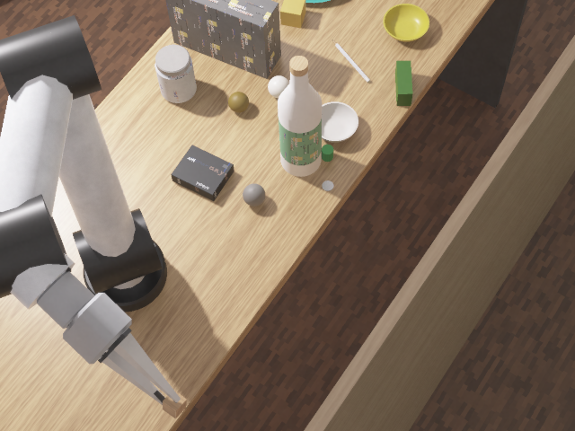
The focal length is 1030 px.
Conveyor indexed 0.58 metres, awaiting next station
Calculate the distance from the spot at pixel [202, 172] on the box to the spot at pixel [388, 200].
Around 0.83 metres

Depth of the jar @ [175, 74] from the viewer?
Around 1.91 metres

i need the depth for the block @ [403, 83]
Around 1.96 metres

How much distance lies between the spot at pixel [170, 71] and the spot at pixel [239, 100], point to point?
Around 0.14 metres

